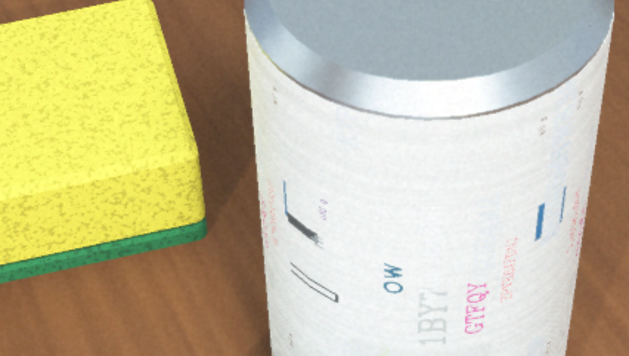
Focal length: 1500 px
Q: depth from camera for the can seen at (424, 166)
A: About 0.257 m
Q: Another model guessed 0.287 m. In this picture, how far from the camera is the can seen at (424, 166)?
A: About 0.257 m
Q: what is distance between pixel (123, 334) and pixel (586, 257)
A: About 0.117 m
